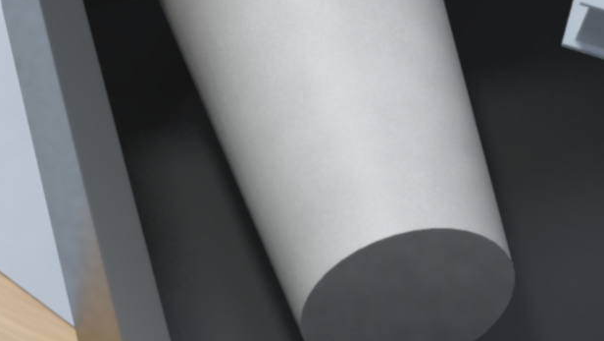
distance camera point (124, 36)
I'd estimate 62.4 centimeters.

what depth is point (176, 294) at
57 centimeters.

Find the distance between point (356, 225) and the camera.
The depth is 51.1 centimeters.

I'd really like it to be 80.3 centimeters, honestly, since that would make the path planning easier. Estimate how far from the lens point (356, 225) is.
Depth: 51.1 centimeters.

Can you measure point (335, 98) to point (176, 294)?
Roughly 6.9 centimeters.

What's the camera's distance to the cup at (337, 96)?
It's 52.9 centimeters away.

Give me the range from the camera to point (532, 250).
About 57.7 centimeters from the camera.

